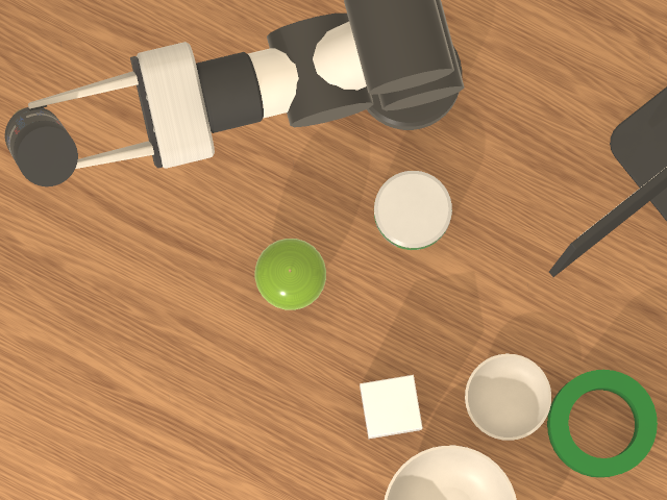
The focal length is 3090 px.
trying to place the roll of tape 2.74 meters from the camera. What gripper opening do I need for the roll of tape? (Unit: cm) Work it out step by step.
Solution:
Distance from the camera: about 333.4 cm
Opposite edges: (549, 436), (655, 410)
Size in pixels = sqrt((655 - 549)^2 + (436 - 410)^2) = 109 px
Actual size = distance from the camera * size in pixels / focal length = 333.4 * 109 / 3090 = 11.8 cm
